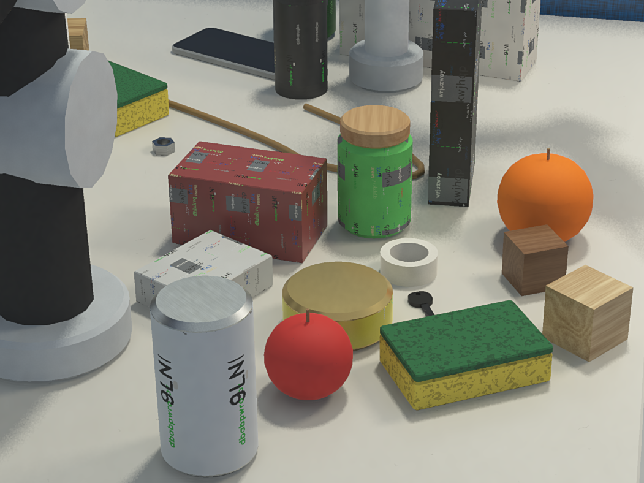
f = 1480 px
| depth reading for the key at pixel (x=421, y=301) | 1171 millimetres |
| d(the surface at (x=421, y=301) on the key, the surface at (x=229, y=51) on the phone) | 551 millimetres |
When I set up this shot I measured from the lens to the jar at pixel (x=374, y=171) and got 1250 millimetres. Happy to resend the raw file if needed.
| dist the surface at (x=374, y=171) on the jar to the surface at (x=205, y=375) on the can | 349 millimetres |
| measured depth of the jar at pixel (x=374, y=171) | 1250 millimetres |
